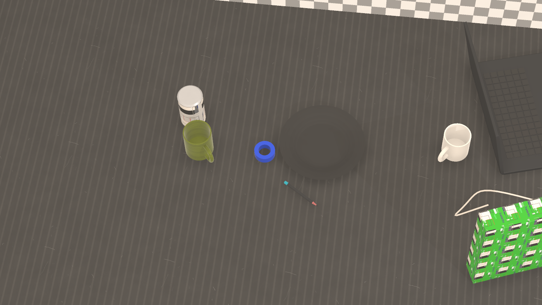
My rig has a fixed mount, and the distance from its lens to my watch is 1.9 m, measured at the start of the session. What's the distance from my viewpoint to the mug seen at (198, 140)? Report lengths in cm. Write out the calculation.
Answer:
True size: about 10.6 cm
Opposite edges: (195, 120), (200, 160)
Size in the image = sqrt((200 - 195)^2 + (160 - 120)^2) = 40 px
Focal length: about 1330 px
Depth = focal length * true size / size in the image = 1330 * 10.6 / 40 = 352.4 cm
